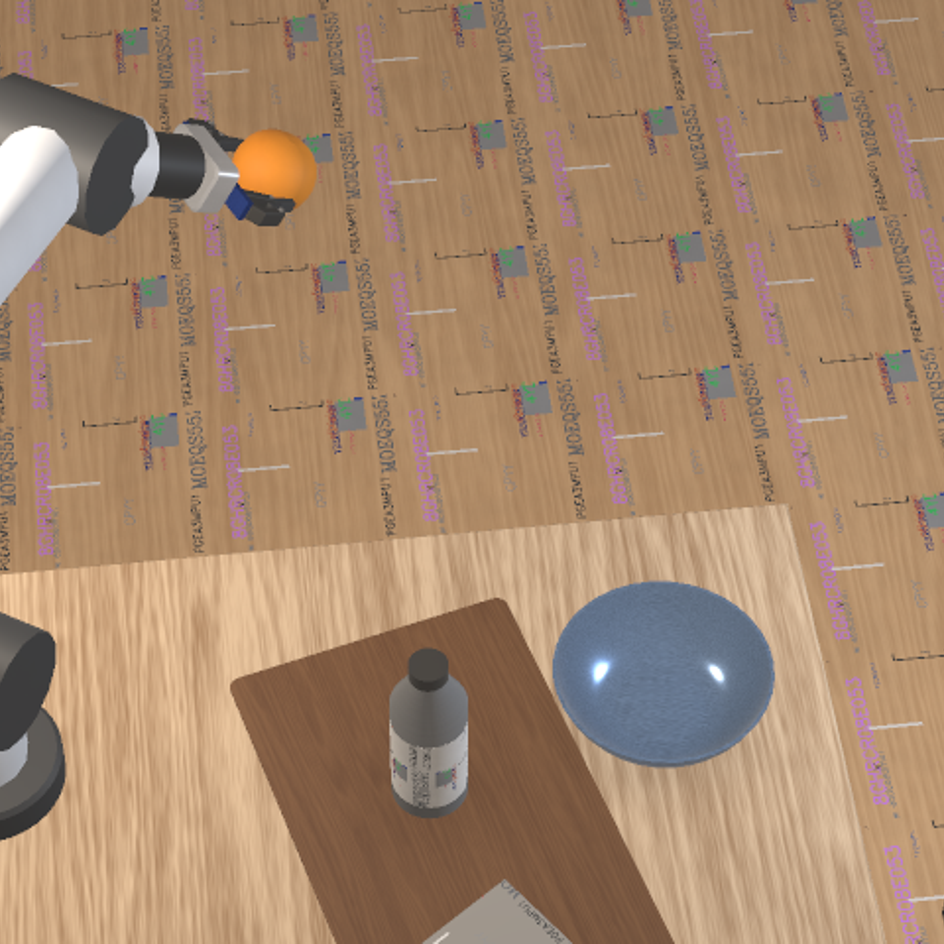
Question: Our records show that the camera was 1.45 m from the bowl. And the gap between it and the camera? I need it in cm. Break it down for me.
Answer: Depth ~ 145.0 cm (as stated)
There's nothing to calculate: the depth is 145.0 cm.
